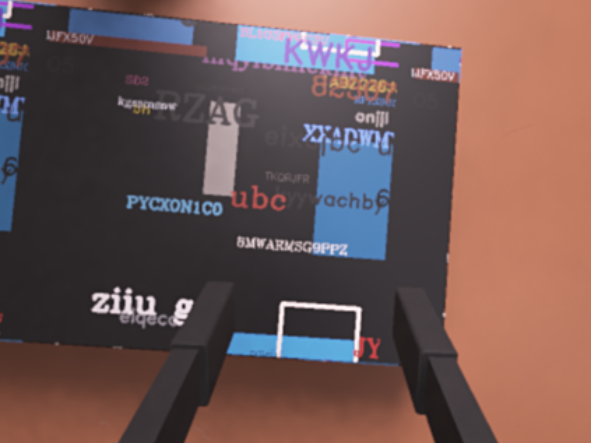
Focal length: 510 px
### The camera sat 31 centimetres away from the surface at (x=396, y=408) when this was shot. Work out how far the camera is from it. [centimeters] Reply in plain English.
It's 31 centimetres away.

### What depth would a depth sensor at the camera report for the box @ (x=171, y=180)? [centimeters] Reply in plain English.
26 centimetres from the camera.

